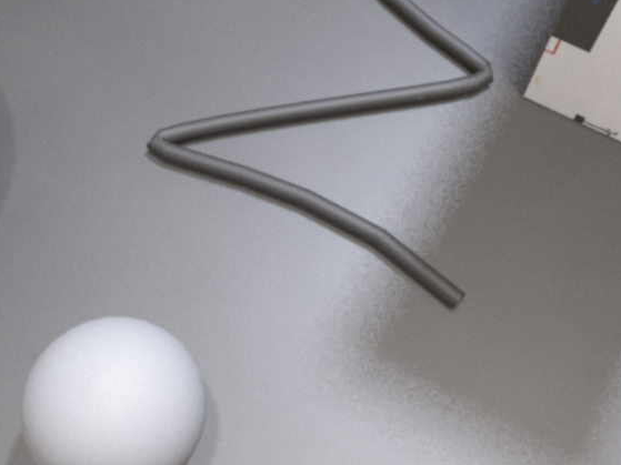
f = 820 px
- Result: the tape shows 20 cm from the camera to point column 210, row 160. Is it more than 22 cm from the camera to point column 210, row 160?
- No
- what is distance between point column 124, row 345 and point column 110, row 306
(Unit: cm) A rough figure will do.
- 4 cm
